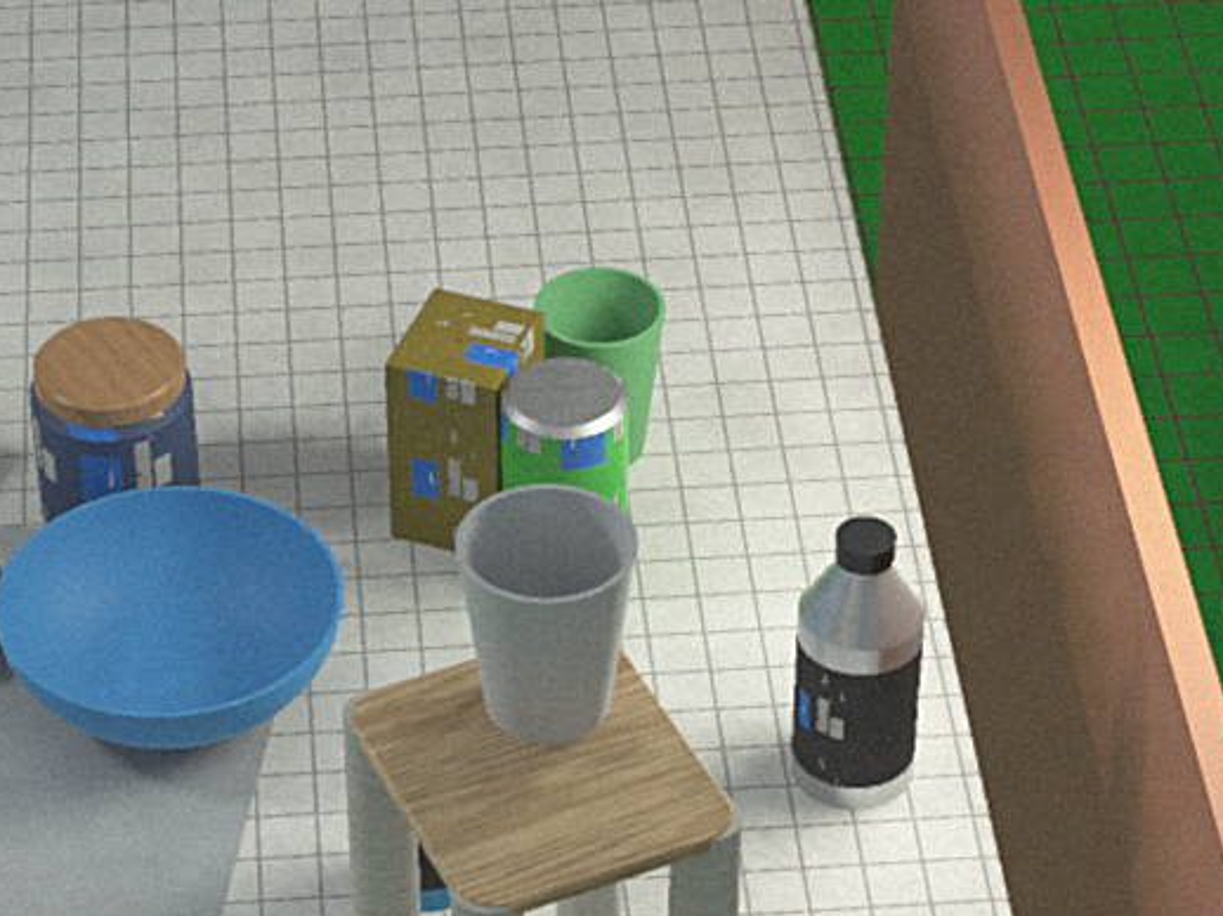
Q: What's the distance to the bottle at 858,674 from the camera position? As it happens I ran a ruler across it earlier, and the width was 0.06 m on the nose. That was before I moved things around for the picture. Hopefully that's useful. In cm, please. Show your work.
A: Physical span ≈ 6.0 cm (from the question)
Edges: (796, 658), (919, 666)
Span in pixels = √((919 − 796)² + (666 − 658)²) = 123 px
Focal length ≈ 4250 px
Depth = focal length × physical span ÷ span in pixels = 4250 × 6.0 ÷ 123 = 207.3 cm
